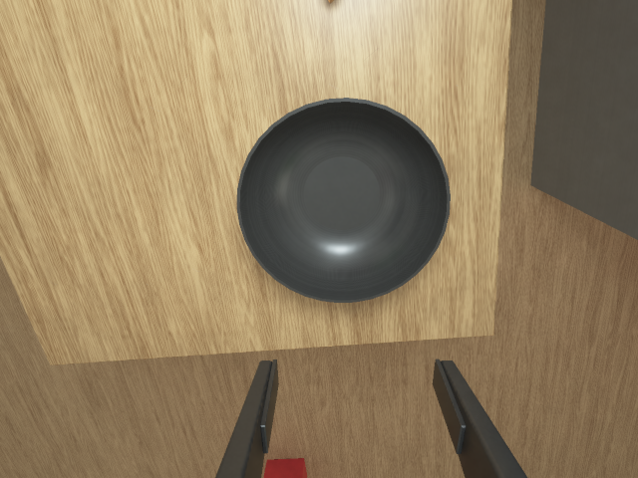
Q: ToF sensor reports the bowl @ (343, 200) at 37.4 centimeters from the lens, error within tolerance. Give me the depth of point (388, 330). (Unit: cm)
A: 43.1
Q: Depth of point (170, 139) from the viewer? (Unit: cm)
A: 36.4
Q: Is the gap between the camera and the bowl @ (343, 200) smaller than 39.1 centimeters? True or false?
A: True.
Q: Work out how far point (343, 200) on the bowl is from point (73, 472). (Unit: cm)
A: 170.6
